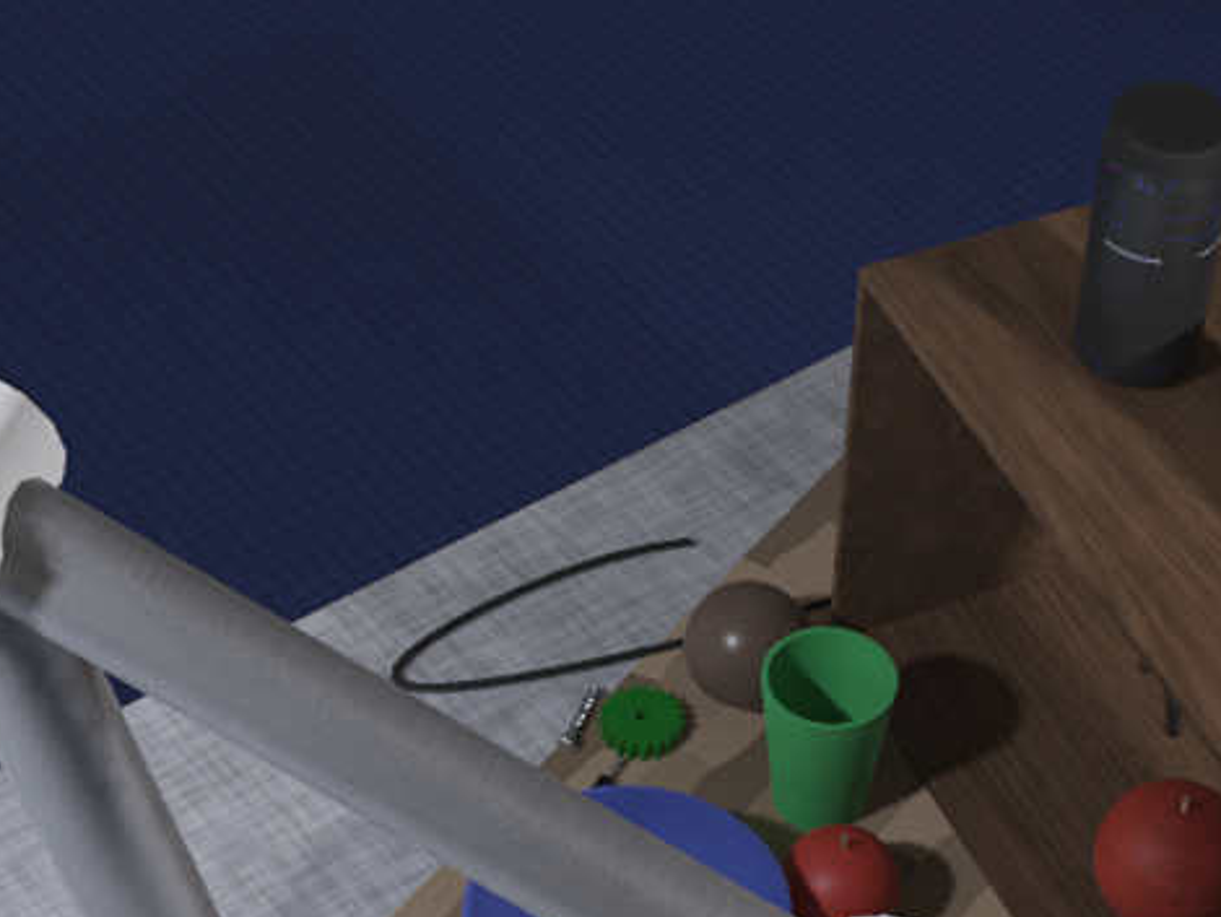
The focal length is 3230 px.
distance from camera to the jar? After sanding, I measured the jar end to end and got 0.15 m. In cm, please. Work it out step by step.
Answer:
True size ≈ 15.0 cm (from the question)
Edges: (1124, 387), (1182, 83)
Size in the image = √((1182 − 1124)² + (387 − 83)²) = 309 px
Distance = focal length × true size ÷ size in the image = 3230 × 15.0 ÷ 309 = 156.8 cm
